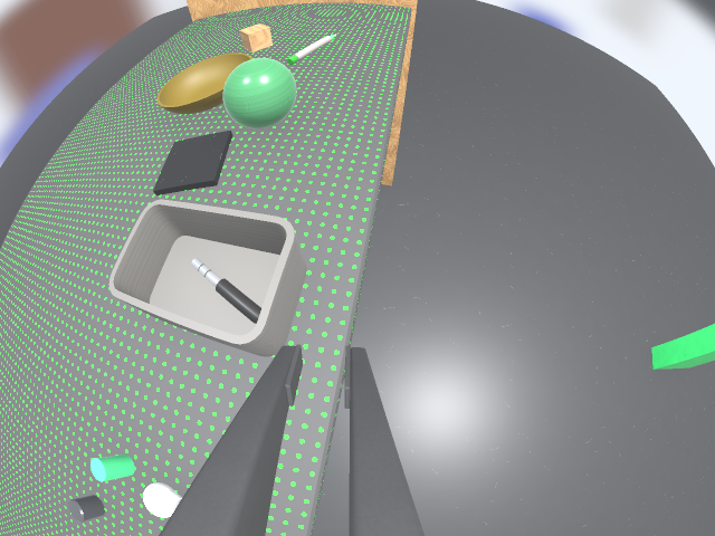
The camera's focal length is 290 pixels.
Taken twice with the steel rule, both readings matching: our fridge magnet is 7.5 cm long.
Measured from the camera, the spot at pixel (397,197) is 97.7 cm away.
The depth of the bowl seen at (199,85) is 27.8 cm.
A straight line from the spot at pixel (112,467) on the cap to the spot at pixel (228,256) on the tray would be 16.5 cm long.
